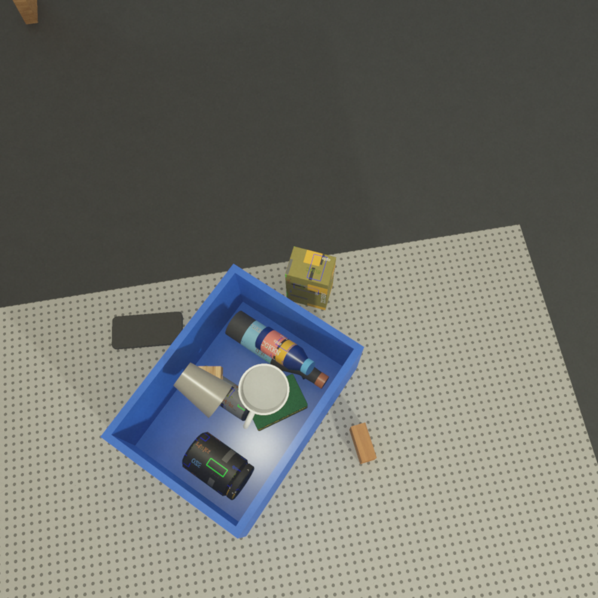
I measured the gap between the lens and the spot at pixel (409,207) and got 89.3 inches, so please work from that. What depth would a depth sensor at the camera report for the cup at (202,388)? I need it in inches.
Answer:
45.7
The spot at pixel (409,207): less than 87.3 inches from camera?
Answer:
no
